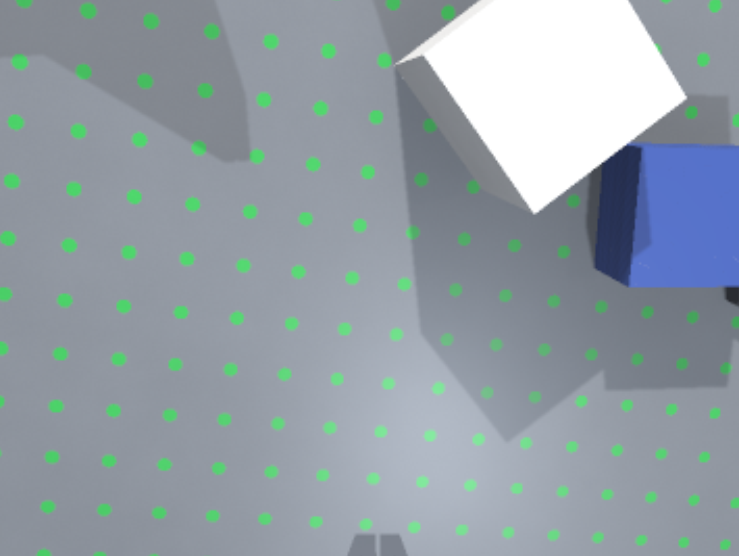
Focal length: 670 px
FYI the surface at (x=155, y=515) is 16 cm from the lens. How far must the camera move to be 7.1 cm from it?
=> 8.9 cm
